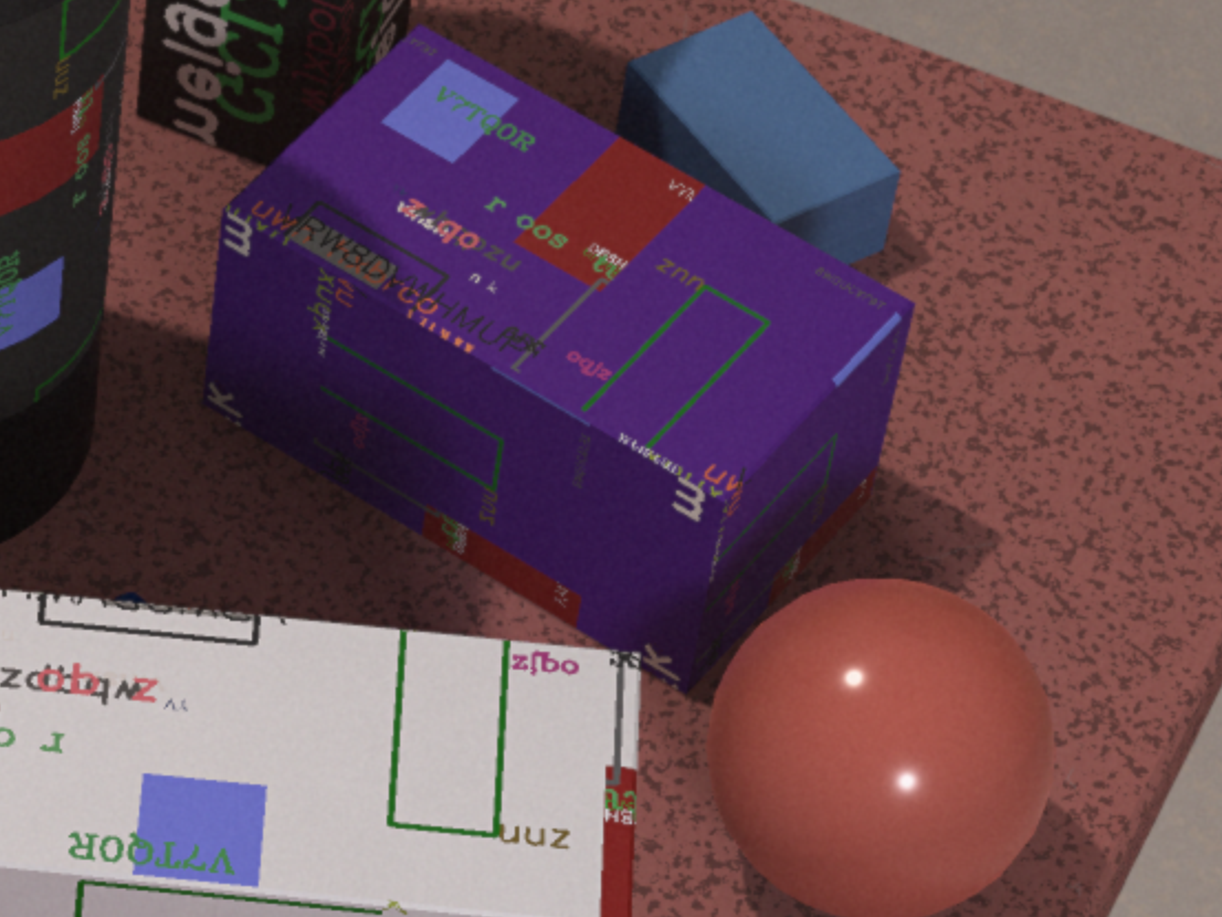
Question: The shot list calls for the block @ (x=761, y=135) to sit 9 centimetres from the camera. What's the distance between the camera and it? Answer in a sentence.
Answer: The block @ (x=761, y=135) sits 134.7 centimetres from the camera.

